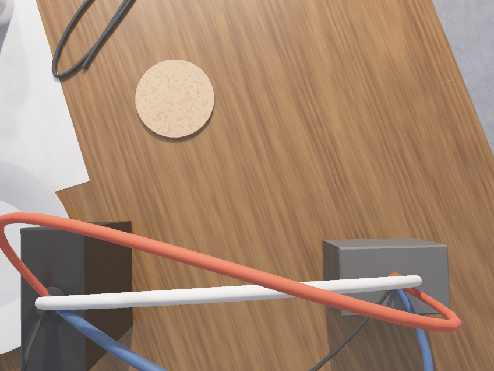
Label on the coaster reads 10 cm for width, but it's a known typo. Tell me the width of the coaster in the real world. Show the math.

Distance from the camera ~ 47.8 cm
Edges: (135, 98), (214, 98)
Size in pixels = 214 - 135 = 79 px
Focal length ~ 410 px
Actual size = distance from the camera * size in pixels / focal length = 47.8 * 79 / 410 = 9.2 cm
